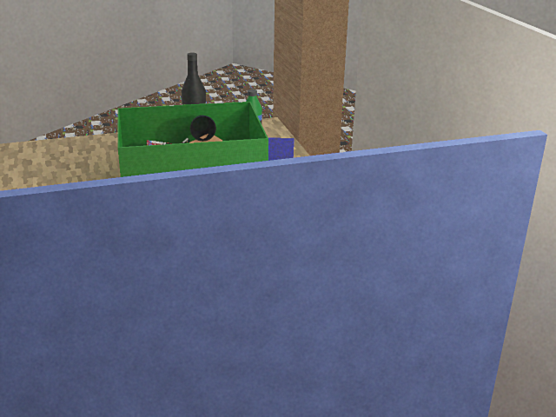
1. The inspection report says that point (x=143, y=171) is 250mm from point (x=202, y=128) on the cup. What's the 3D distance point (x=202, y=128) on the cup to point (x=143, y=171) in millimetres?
The stated value is 250mm.
